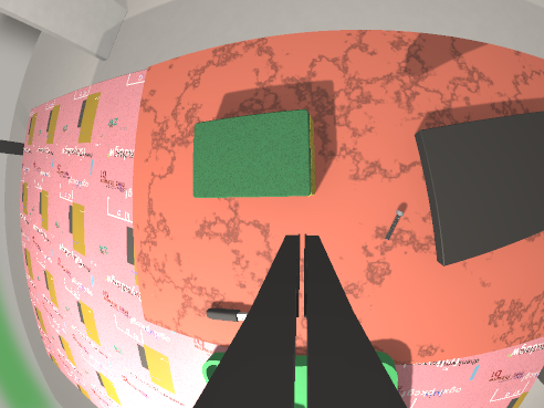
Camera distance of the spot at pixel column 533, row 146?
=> It's roughly 139 millimetres from the lens.
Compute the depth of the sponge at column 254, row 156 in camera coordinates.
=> Depth: 211 millimetres.
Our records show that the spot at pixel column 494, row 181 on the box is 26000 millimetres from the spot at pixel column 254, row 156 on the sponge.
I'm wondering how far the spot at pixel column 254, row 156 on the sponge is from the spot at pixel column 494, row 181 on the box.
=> It looks closer to 223 millimetres, so I'd double-check that 26000 millimetres.
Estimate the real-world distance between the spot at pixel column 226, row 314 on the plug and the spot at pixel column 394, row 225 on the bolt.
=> The distance is about 197 millimetres.
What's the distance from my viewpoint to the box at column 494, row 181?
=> Roughly 158 millimetres from the viewpoint.
